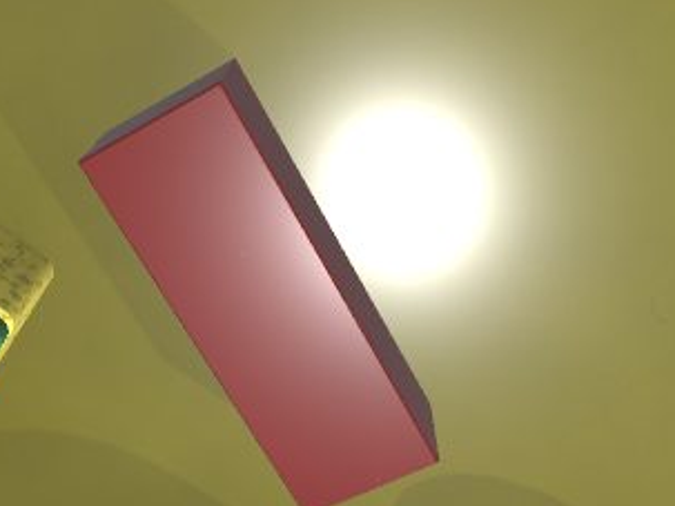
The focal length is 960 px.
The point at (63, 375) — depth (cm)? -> ~22.3 cm
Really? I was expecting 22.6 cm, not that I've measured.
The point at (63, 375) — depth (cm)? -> ~22.3 cm
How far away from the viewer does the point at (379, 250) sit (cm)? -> ~21.1 cm
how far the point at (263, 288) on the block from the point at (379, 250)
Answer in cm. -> ~3.4 cm
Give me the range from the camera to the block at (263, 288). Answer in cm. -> ~18.7 cm
